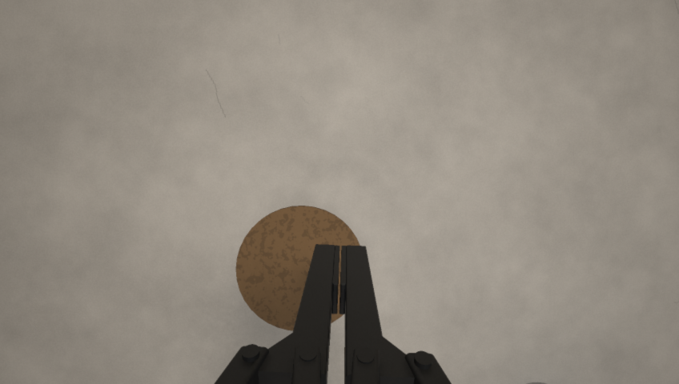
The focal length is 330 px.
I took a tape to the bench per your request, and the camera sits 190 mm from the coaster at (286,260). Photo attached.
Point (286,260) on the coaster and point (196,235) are 54 mm apart.
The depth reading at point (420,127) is 191 mm.
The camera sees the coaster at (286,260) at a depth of 190 mm.
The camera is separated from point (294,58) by 184 mm.
